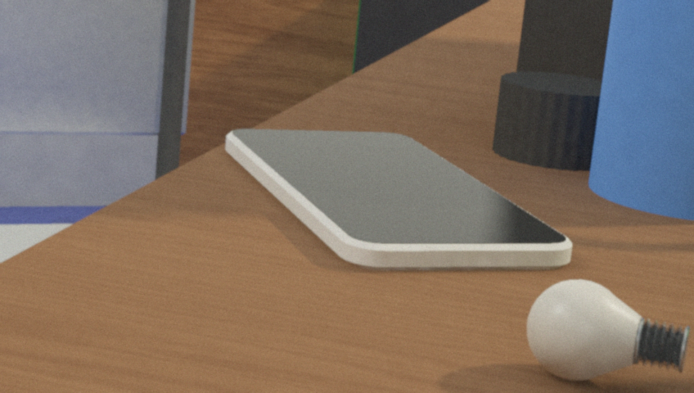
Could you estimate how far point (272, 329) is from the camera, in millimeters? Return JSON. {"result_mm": 411}
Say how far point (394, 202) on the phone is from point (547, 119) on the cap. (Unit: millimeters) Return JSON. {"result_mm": 129}
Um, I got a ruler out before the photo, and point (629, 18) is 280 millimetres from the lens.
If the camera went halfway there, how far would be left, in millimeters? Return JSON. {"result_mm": 140}
